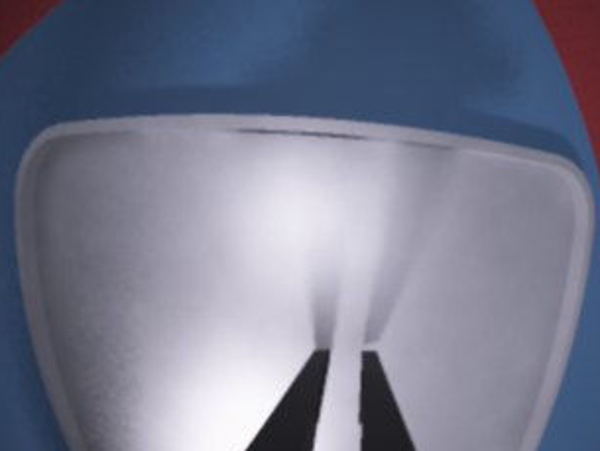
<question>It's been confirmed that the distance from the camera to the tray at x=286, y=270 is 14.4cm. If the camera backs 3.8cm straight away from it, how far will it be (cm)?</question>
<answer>18.2cm</answer>
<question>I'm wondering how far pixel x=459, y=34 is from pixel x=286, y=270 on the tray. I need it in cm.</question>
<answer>About 14.1cm</answer>
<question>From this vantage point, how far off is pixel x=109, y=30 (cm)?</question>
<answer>About 13.5cm</answer>
